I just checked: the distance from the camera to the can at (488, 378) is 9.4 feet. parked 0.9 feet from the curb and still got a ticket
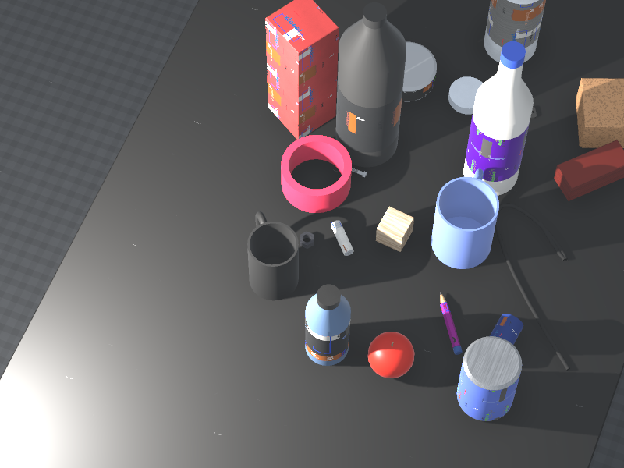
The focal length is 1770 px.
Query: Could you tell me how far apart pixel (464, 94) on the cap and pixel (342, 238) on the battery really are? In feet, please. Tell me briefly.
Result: I get 1.2 feet.
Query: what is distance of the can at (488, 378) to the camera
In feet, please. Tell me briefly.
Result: The depth is 9.4 feet.
